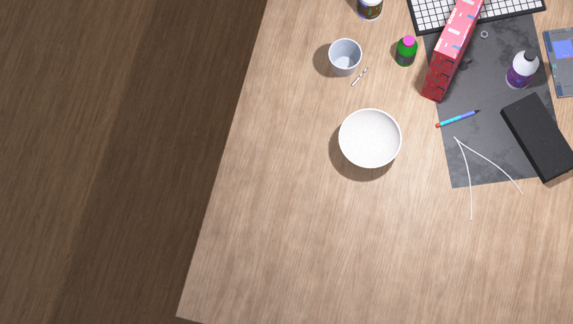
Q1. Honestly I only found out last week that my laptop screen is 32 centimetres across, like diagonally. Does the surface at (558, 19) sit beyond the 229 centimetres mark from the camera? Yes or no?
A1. Yes

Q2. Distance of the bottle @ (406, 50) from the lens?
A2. About 268 centimetres.

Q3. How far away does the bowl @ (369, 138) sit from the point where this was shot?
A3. Close to 270 centimetres.

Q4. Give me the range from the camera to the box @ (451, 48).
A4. Close to 245 centimetres.

